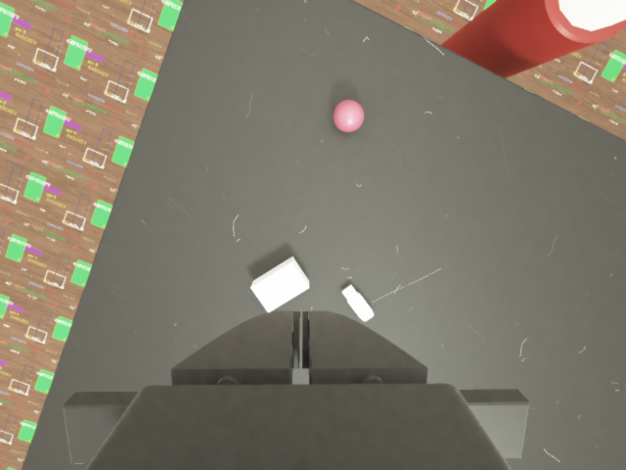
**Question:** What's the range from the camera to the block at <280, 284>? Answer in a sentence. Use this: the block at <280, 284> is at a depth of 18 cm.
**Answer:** That's 18 cm.

